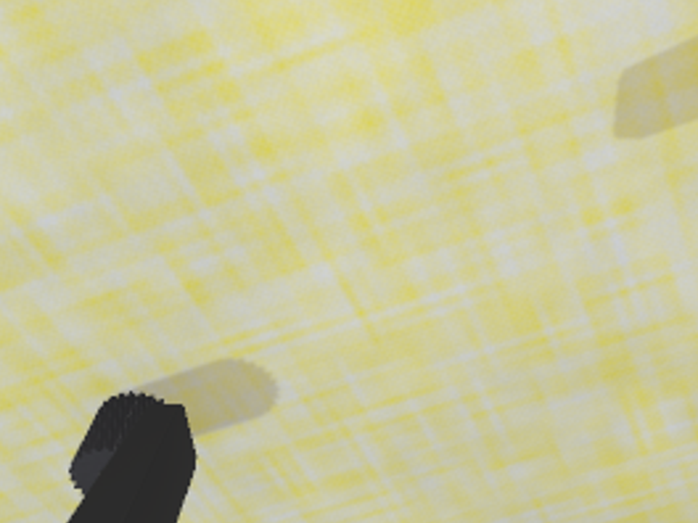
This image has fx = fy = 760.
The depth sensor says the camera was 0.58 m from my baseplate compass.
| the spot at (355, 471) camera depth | 0.239 m |
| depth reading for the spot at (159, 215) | 0.192 m |
